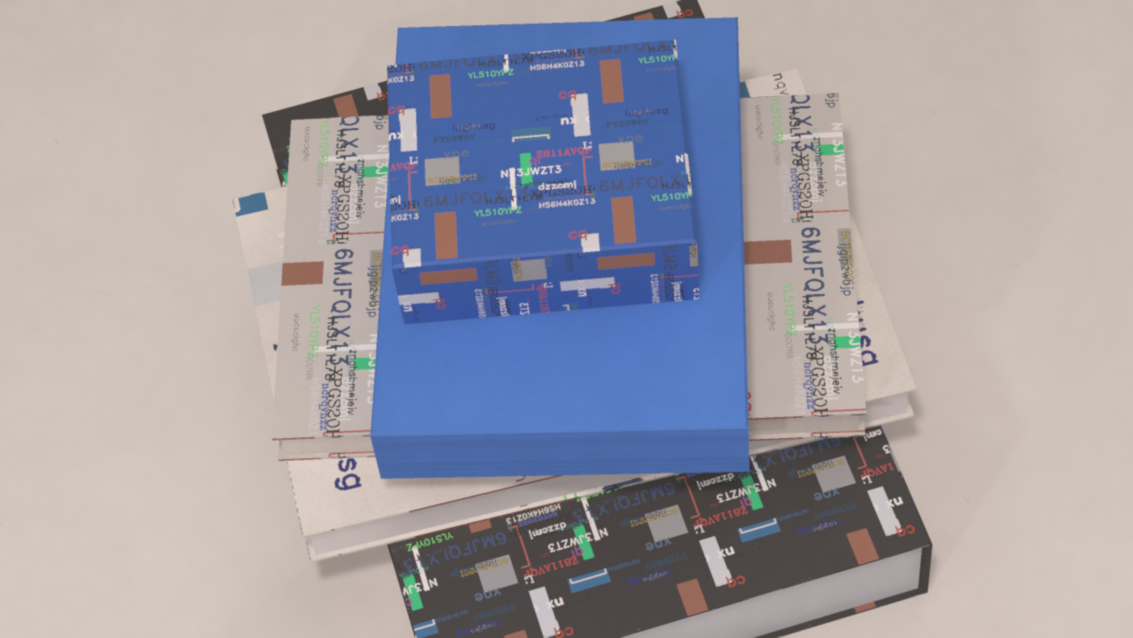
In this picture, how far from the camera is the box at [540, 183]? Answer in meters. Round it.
0.76 m
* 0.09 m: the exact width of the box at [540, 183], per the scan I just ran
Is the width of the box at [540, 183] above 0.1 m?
no
